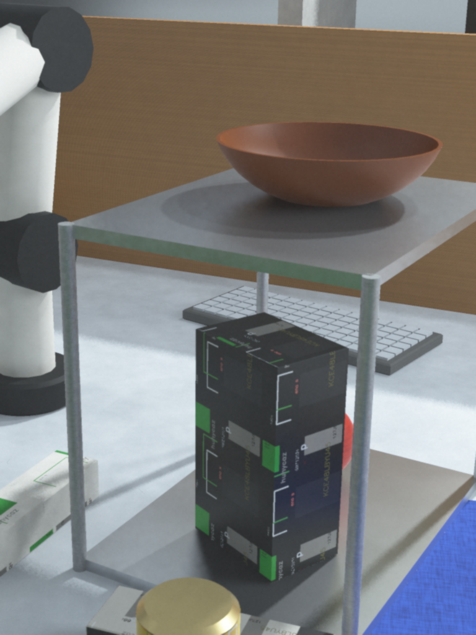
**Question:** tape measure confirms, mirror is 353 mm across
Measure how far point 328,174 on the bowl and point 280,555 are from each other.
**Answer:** From point 328,174 on the bowl to point 280,555 it is 278 mm.

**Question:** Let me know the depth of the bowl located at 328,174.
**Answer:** The distance between the lens and the bowl located at 328,174 is 714 mm.

